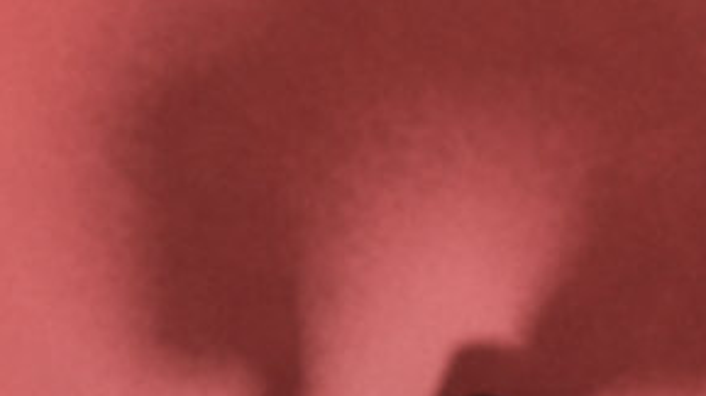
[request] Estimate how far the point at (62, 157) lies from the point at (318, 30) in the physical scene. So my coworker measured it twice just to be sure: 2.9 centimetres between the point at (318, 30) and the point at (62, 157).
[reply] 2.9 centimetres
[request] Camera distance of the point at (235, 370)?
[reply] Approx. 14 centimetres
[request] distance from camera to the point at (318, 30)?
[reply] Approx. 13 centimetres
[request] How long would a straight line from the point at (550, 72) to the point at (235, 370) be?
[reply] Approx. 4.5 centimetres
